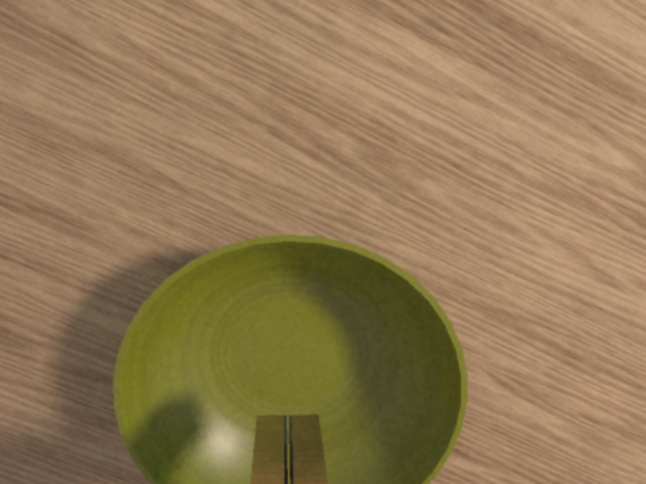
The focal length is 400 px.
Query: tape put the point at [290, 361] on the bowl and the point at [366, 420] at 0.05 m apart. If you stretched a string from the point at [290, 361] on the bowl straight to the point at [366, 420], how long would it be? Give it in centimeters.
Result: The stated value is 5 centimetres.
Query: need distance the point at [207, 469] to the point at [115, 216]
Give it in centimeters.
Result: Straight line: 13.3 centimetres.
